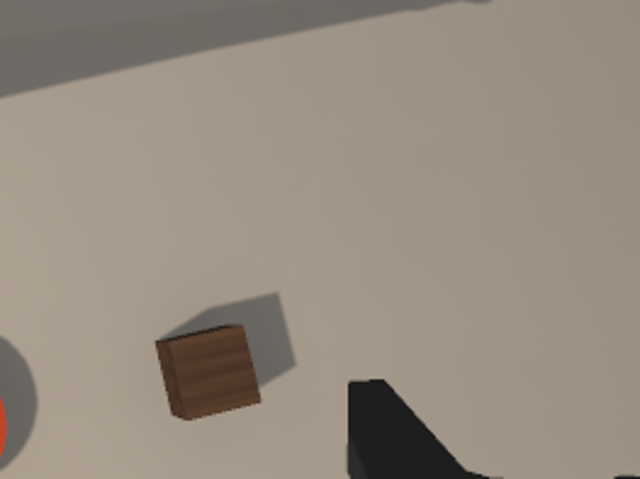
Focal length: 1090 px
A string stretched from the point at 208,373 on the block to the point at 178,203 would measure 7.3 cm.
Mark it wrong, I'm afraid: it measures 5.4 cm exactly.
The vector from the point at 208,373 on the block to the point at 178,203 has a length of 5.4 cm.
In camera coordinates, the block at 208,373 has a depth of 30.6 cm.
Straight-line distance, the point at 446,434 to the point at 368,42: 12.2 cm.
